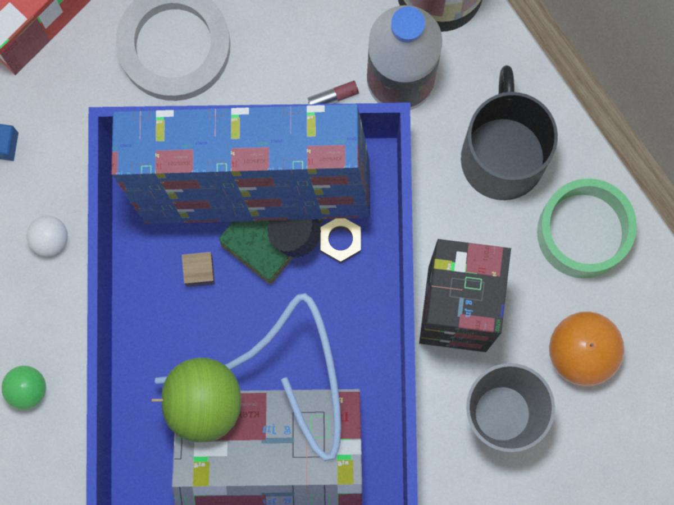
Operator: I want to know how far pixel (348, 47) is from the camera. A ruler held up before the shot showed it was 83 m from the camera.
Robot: Roughly 1.93 m. The 83 m figure must have the wrong number or unit.
